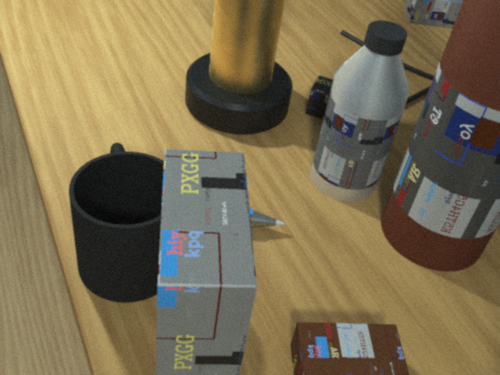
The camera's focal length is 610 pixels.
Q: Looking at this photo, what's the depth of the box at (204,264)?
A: The box at (204,264) is at a depth of 24.8 cm.
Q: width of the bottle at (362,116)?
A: Width-wise, the bottle at (362,116) comes in at 5.9 cm.
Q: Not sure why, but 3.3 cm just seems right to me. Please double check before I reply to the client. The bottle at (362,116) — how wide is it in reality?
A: The span of the bottle at (362,116) from edge to edge is 5.9 cm.
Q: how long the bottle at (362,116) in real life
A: The overall length of the bottle at (362,116) works out to 15.7 cm.
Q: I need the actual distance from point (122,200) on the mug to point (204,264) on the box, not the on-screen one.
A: The Euclidean distance from point (122,200) on the mug to point (204,264) on the box measures 22.7 cm.
